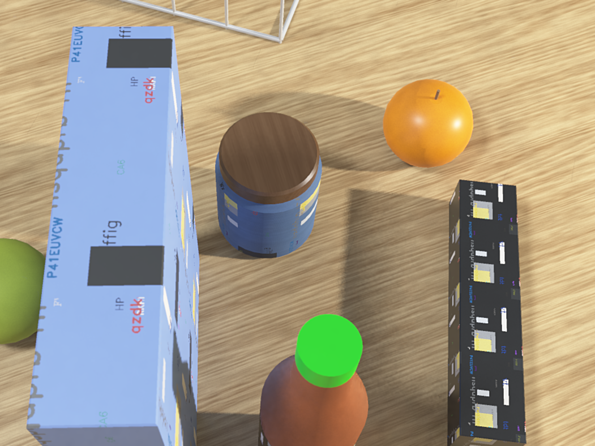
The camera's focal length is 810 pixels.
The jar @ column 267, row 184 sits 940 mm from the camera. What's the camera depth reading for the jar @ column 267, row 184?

940 mm

